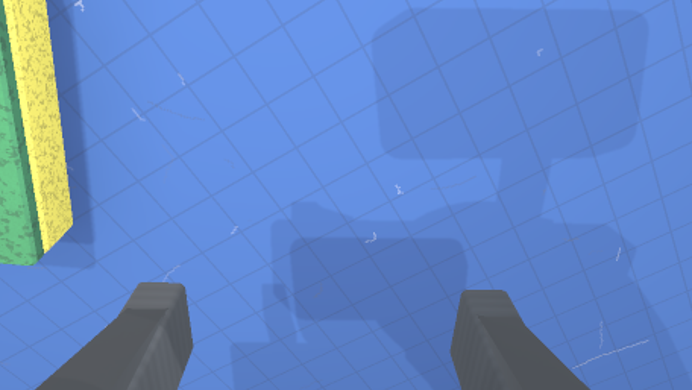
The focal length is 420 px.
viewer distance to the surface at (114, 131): 15 cm
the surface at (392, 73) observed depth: 15 cm
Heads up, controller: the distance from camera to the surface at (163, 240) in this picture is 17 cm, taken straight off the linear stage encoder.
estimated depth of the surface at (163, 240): 17 cm
